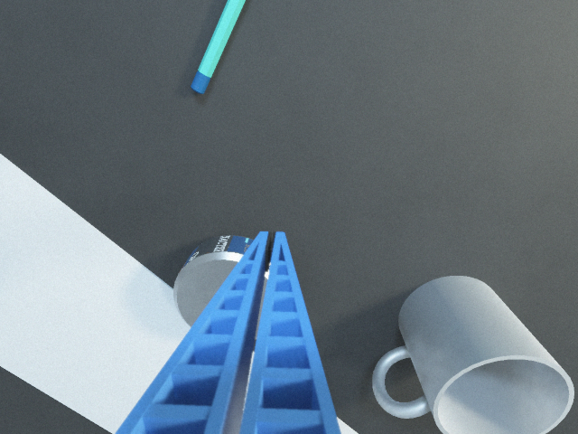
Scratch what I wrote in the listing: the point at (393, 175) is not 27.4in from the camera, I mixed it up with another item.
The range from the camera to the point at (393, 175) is 9.5in.
